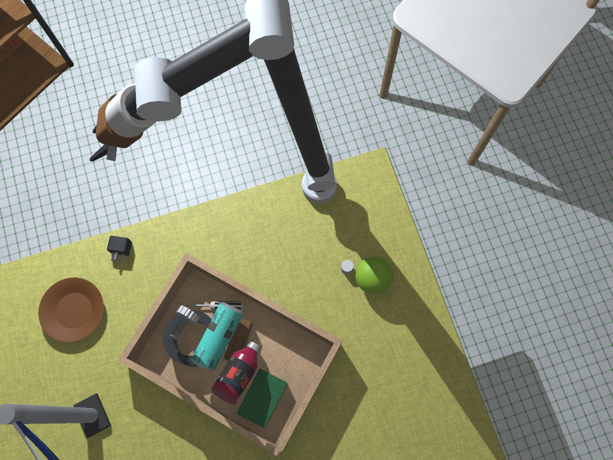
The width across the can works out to 0.05 m.
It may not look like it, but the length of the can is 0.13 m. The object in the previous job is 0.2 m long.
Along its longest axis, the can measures 0.13 m.
